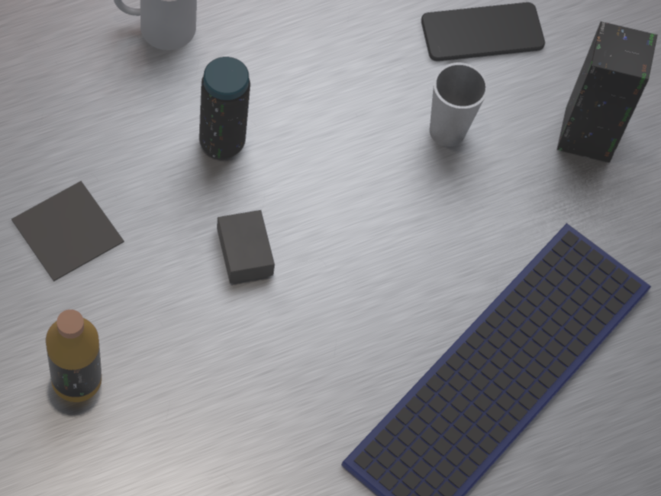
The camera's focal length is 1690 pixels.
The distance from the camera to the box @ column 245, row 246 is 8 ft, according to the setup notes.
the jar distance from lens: 8 ft
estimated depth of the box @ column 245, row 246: 8 ft
